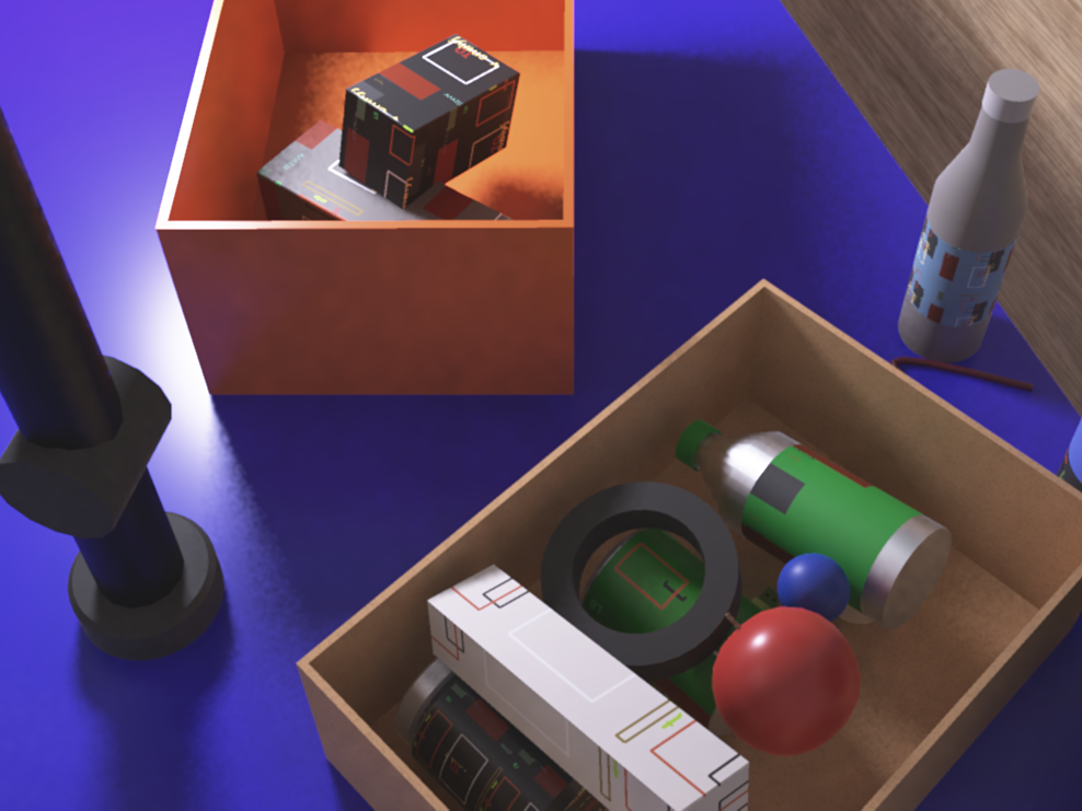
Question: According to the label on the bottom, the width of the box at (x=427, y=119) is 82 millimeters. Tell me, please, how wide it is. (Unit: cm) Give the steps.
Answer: True size ~ 8.2 cm, as given
There's nothing to calculate: the width is 8.2 cm.
